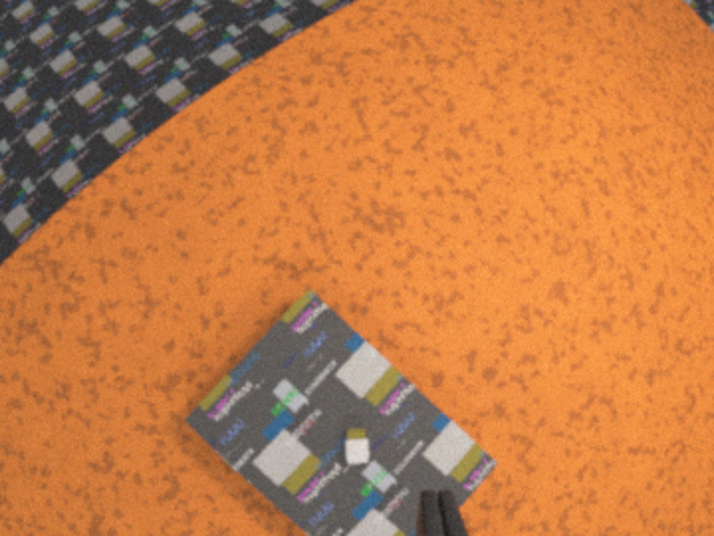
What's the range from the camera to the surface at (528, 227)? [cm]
51 centimeters
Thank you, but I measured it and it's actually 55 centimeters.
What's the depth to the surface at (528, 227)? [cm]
55 centimeters
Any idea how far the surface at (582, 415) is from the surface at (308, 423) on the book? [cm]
30 centimeters
